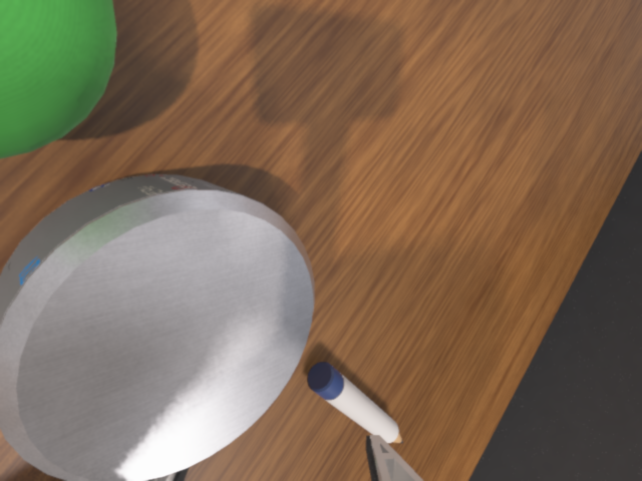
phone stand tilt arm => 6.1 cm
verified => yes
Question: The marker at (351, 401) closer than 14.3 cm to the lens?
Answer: No

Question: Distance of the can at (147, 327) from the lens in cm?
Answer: Approx. 8.6 cm

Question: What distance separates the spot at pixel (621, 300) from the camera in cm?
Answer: Approx. 55.8 cm

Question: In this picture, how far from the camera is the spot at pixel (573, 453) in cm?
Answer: Approx. 48.6 cm

